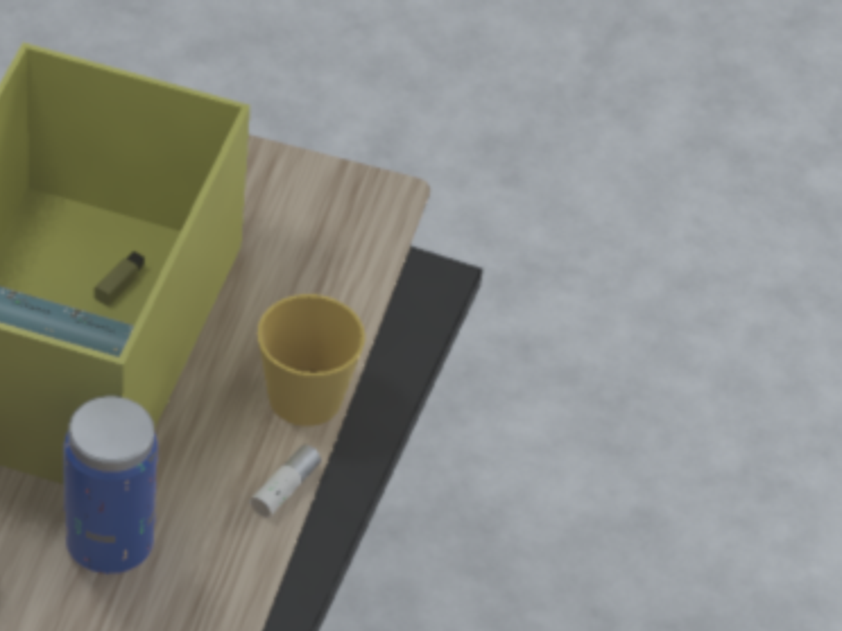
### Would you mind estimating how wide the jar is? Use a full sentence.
The true width of the jar is 7 centimeters.

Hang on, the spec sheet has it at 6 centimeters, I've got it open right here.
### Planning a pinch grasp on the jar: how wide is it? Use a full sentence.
For the jar, the width is 6 centimeters.

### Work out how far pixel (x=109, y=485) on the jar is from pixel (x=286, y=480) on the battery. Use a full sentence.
Going straight from pixel (x=109, y=485) on the jar to pixel (x=286, y=480) on the battery covers 17 centimeters.

